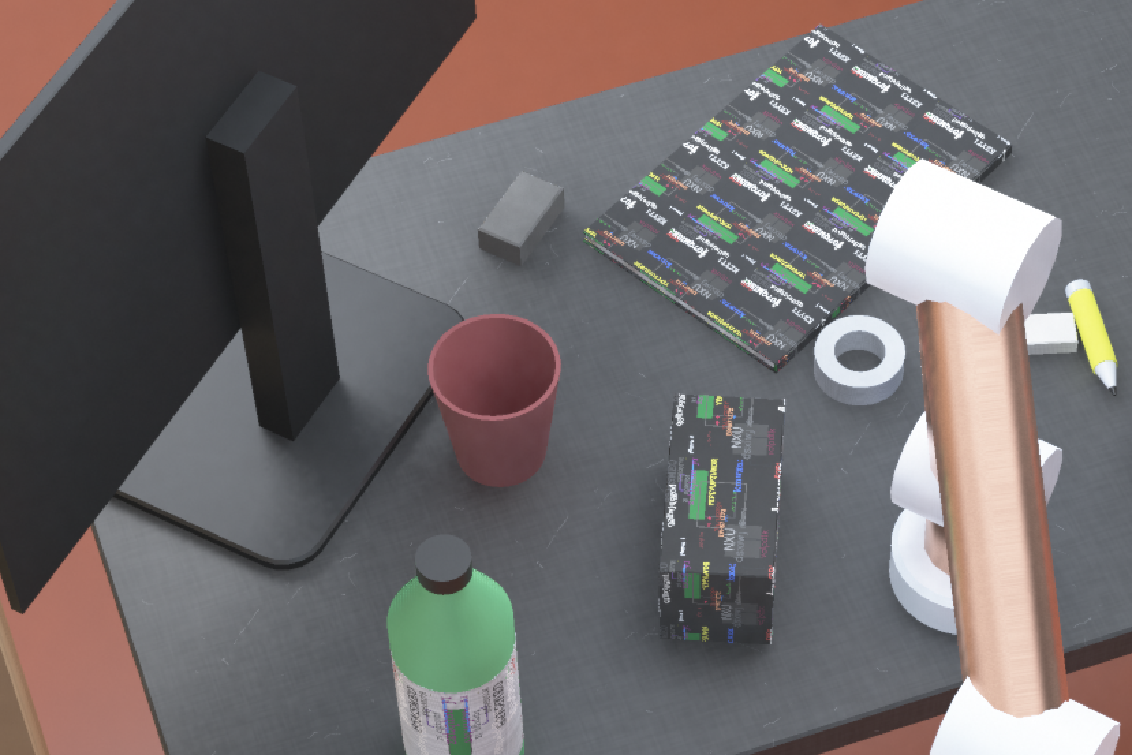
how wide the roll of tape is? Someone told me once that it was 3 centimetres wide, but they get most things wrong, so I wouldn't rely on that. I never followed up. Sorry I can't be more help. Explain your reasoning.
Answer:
Depth ≈ 204.2 cm
Edge pixels: (814, 360), (903, 360)
Apparent size = 903 - 814 = 89 px
Focal length ≈ 3310 px
Real size = depth * apparent size / focal length = 204.2 * 89 / 3310 = 5.5 cm
